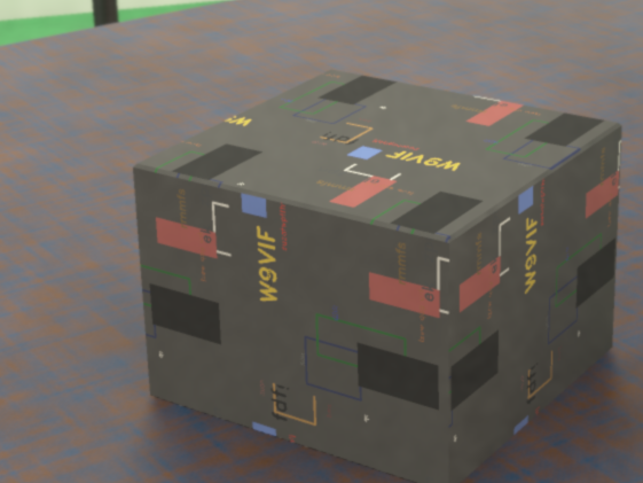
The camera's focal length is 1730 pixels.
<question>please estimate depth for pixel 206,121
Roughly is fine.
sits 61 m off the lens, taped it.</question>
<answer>That 61 m doesn't fit this picture. I'd estimate 61cm.</answer>
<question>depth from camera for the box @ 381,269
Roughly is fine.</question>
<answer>37cm</answer>
